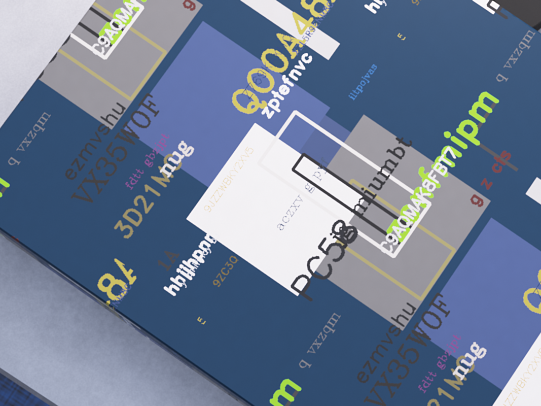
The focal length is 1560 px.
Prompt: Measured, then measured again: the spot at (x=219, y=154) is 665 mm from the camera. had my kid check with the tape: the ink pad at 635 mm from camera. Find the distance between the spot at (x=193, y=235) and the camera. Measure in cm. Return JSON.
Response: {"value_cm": 65.9}

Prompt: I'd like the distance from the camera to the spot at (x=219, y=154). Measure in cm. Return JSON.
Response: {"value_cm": 66.5}

